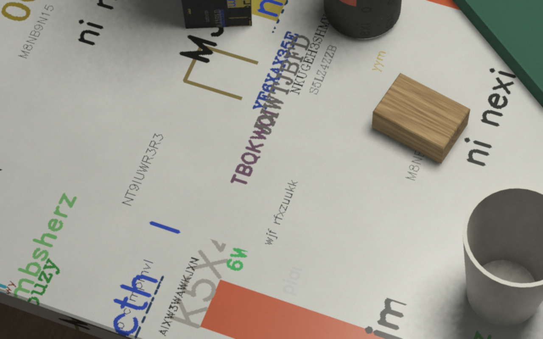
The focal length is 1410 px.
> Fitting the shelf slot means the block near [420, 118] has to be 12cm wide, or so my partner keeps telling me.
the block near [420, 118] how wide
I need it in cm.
about 6.9 centimetres
